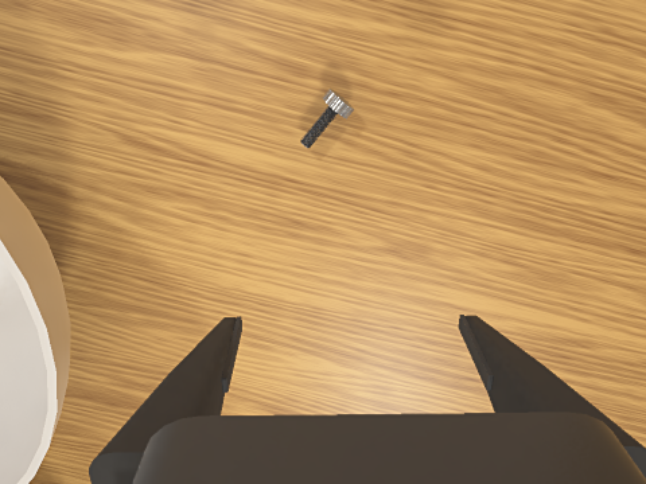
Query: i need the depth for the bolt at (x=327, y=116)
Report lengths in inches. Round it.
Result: About 8 in
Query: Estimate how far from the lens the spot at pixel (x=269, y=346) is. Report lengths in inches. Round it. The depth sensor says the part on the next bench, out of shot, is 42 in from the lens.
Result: About 10 in
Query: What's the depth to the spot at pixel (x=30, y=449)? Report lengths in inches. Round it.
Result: About 8 in
